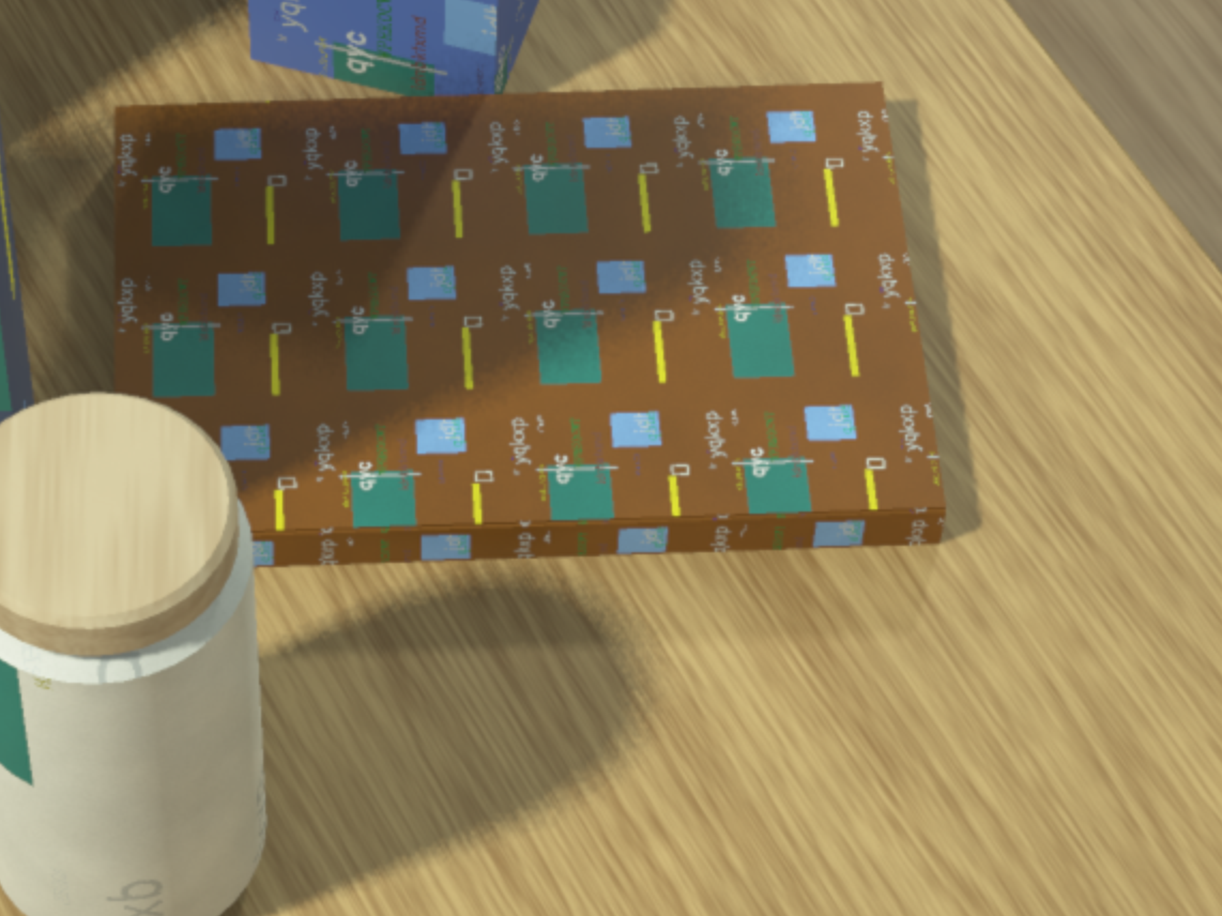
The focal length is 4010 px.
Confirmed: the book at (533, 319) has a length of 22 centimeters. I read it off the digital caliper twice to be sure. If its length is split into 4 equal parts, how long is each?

5.5 centimeters.

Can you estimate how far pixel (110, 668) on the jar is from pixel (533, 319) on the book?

24.3 centimeters.

